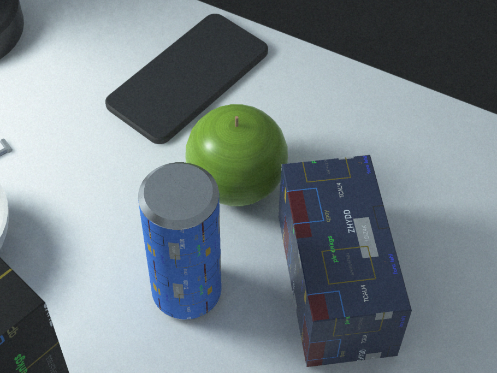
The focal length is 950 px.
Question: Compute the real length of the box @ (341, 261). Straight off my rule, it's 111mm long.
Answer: 111mm

